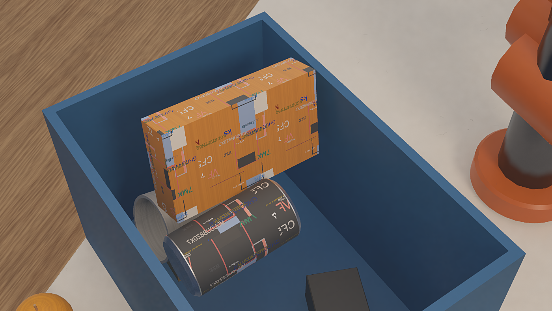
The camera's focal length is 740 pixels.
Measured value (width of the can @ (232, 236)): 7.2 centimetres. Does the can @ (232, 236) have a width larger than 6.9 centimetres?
yes
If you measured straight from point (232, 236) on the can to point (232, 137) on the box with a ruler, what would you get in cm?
10.2 centimetres
